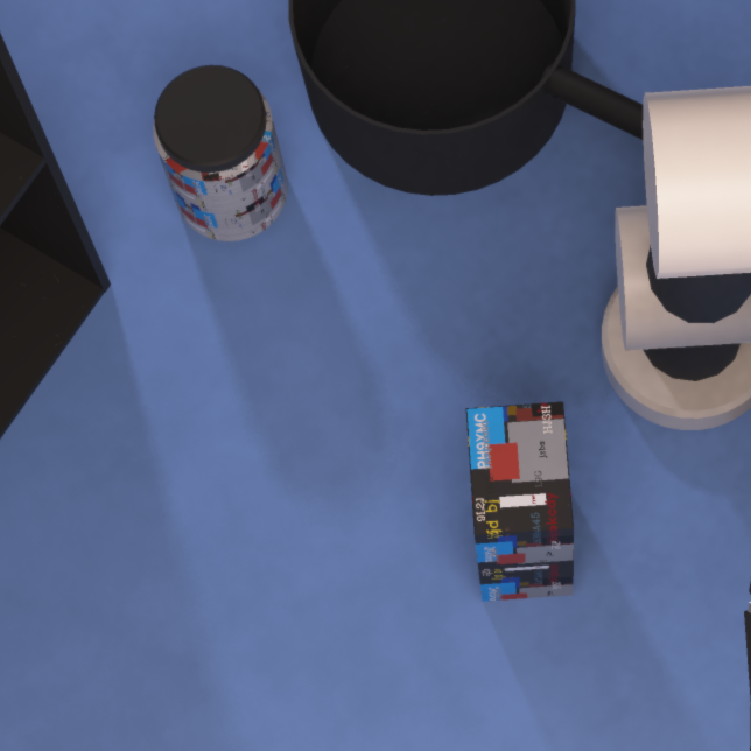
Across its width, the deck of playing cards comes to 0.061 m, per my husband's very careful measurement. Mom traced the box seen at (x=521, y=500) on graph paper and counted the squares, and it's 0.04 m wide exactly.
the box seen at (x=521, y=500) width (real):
0.04 m
